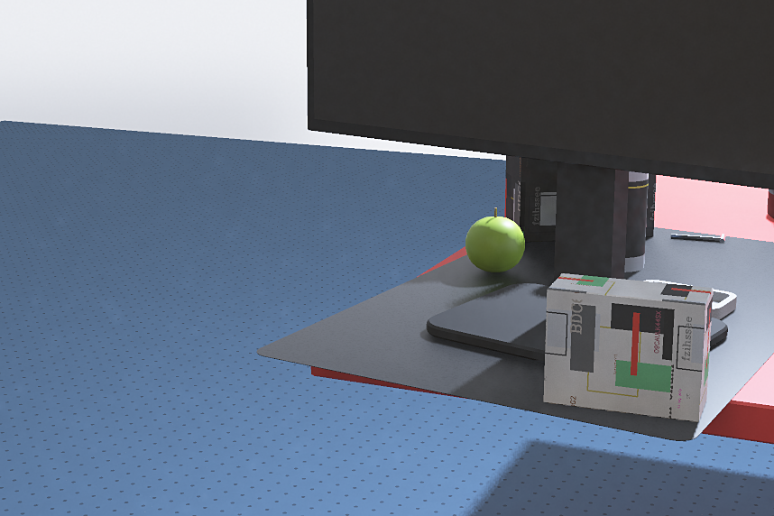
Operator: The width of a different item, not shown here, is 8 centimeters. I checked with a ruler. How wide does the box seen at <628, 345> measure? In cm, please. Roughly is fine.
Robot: about 11 centimeters
